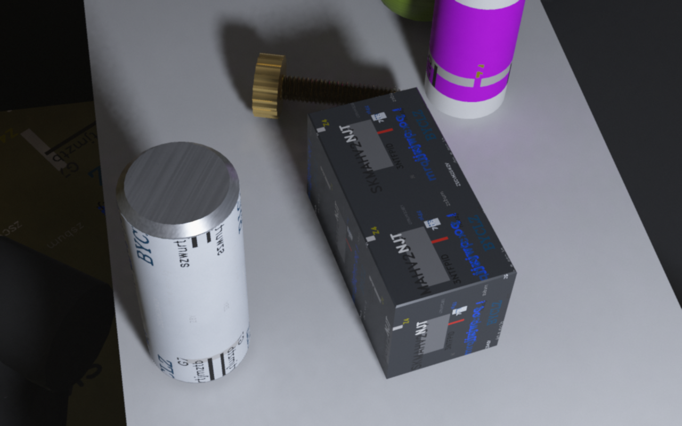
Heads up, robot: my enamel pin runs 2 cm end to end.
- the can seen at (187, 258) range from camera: 48 cm
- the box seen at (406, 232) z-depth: 54 cm
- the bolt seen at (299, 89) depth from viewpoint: 66 cm
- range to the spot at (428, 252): 54 cm
